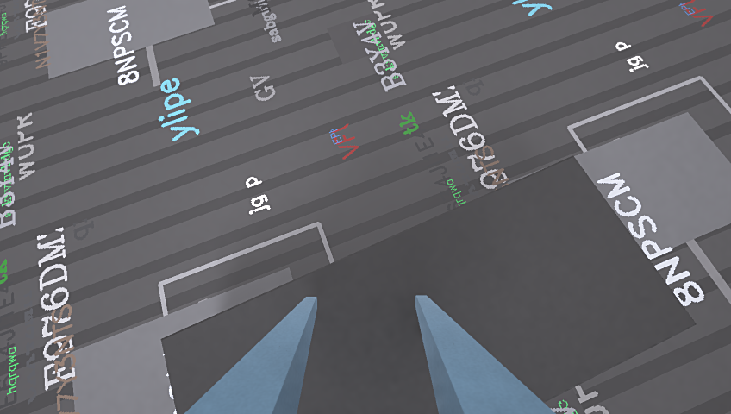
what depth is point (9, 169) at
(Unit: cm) 20.5
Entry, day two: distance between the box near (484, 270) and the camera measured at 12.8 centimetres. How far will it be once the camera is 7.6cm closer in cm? 5.2
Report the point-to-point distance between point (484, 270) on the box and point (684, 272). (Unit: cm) 12.4
